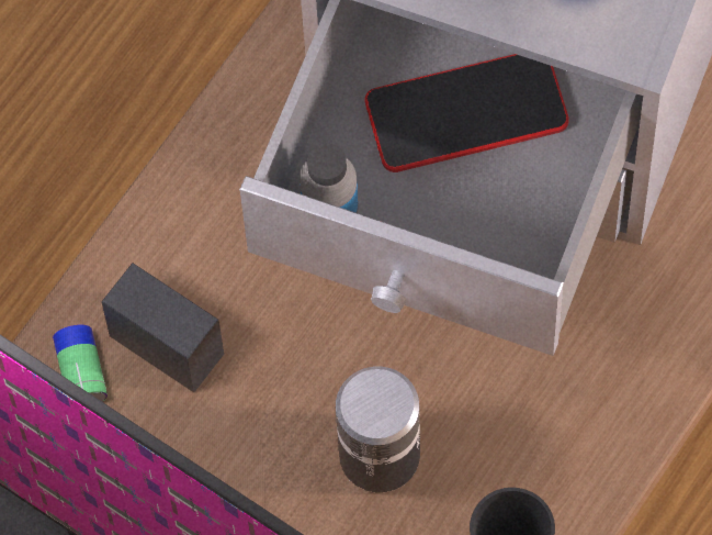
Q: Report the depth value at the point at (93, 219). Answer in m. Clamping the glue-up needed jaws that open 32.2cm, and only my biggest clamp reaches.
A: 3.82 metres
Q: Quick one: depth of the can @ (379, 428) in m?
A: 2.77 metres
